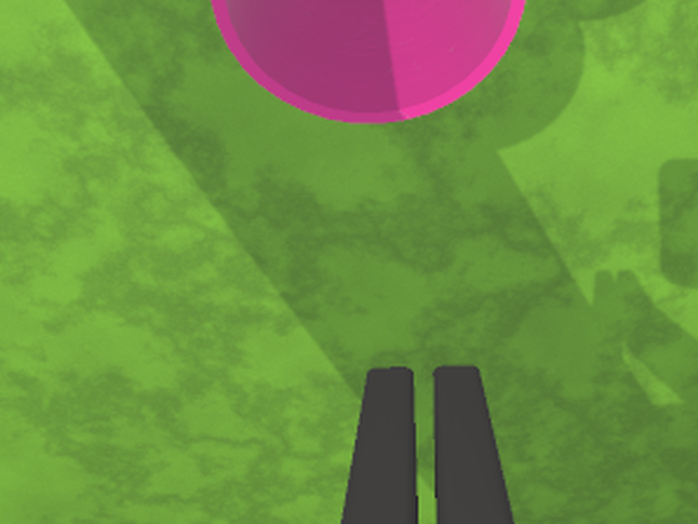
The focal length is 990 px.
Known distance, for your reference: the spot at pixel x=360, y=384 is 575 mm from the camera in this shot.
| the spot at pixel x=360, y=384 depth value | 575 mm |
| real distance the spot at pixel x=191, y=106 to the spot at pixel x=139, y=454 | 249 mm |
